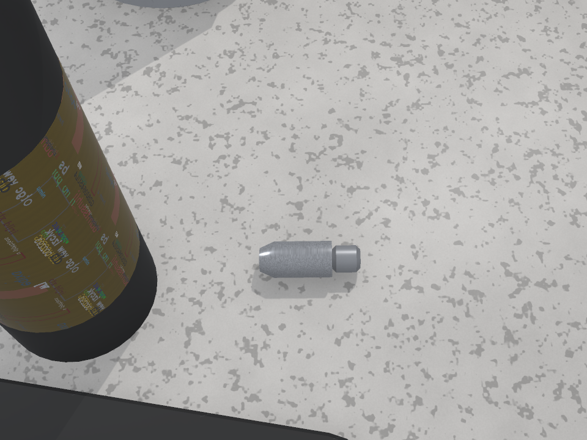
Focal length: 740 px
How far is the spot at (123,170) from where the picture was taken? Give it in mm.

approximately 407 millimeters

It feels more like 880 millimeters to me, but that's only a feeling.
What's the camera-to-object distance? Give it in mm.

approximately 407 millimeters

